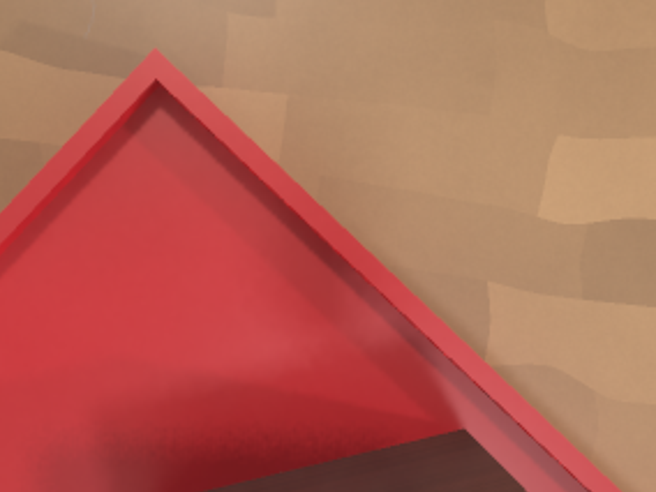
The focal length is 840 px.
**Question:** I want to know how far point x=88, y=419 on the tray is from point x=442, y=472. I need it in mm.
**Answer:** 68 millimeters

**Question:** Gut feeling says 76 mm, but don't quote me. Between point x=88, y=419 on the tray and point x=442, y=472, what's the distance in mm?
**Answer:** 68 millimeters

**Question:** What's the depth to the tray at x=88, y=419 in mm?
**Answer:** 165 millimeters

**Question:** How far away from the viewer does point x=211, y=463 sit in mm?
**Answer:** 169 millimeters

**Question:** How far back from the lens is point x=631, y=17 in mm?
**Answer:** 176 millimeters

